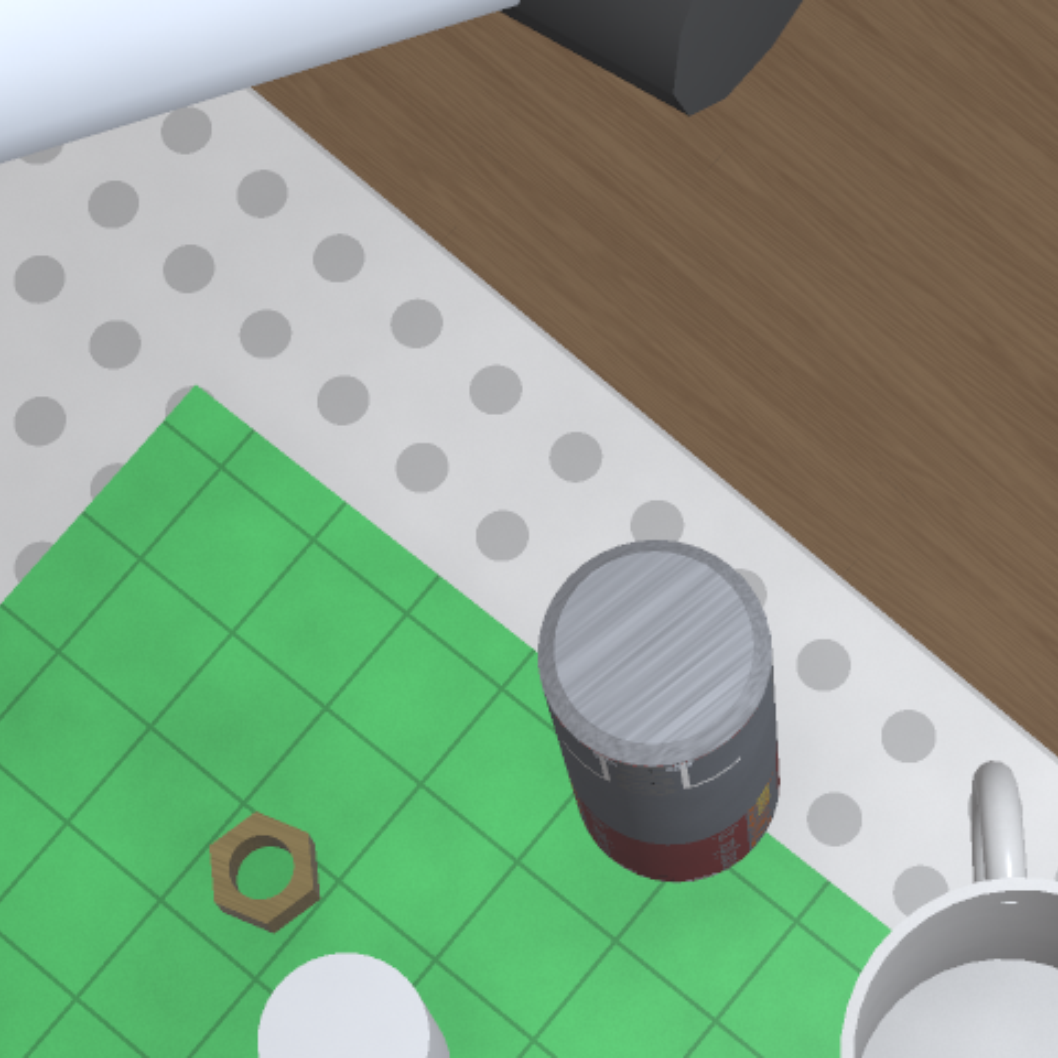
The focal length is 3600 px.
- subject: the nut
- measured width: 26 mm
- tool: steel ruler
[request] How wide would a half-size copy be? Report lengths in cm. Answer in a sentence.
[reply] Going by the figure you gave, it's 1.3 centimeters.
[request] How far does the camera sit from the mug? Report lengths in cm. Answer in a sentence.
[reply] The depth is 81.5 centimeters.
